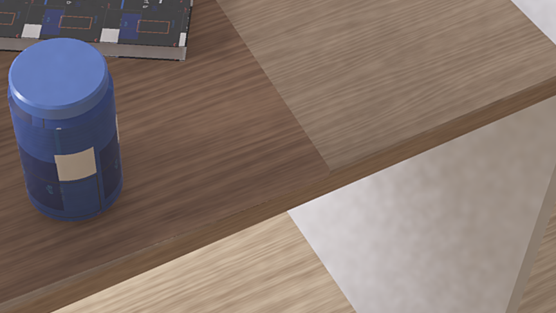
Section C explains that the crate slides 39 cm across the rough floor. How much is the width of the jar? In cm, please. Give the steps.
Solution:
Depth ≈ 87.9 cm
Endpoints: (15, 135), (117, 124)
Apparent size = √((117 − 15)² + (135 − 124)²) = 103 px
Focal length ≈ 1150 px
Actual size = depth × apparent size ÷ focal length = 87.9 × 103 ÷ 1150 = 7.9 cm
